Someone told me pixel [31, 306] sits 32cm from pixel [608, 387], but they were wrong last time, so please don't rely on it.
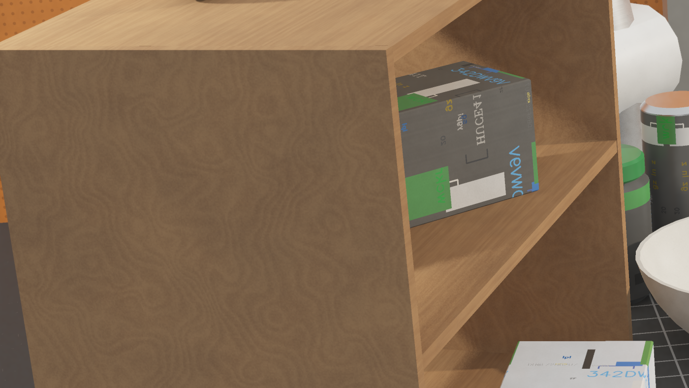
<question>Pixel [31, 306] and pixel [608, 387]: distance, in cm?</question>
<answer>29.7cm</answer>
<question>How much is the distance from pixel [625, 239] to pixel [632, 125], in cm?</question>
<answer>31.3cm</answer>
